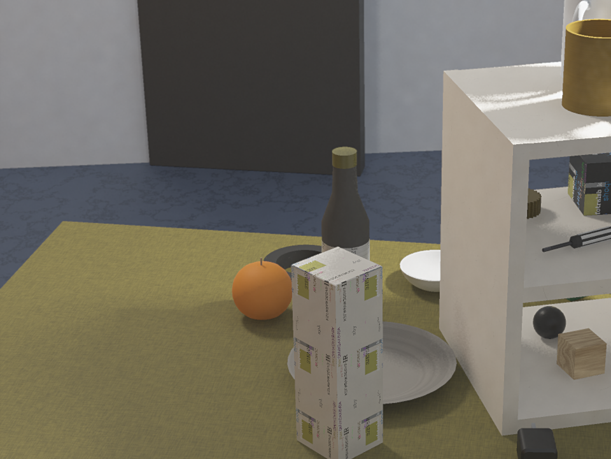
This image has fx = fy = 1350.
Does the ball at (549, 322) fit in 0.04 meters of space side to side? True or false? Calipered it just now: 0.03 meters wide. True
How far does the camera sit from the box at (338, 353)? Approx. 1.04 meters
